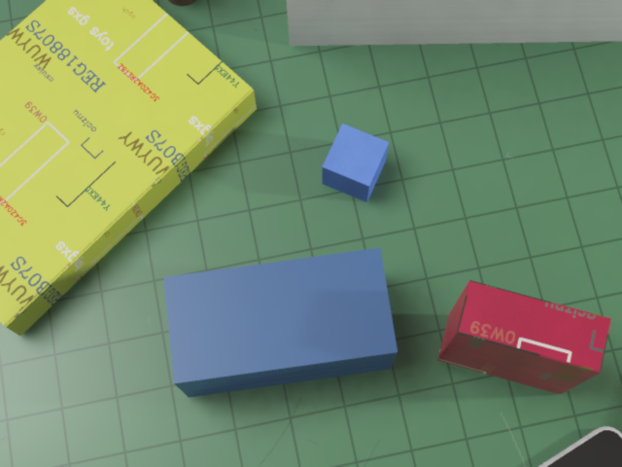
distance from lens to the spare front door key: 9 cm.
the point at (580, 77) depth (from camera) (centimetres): 61
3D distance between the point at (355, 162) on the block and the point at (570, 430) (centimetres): 19.5
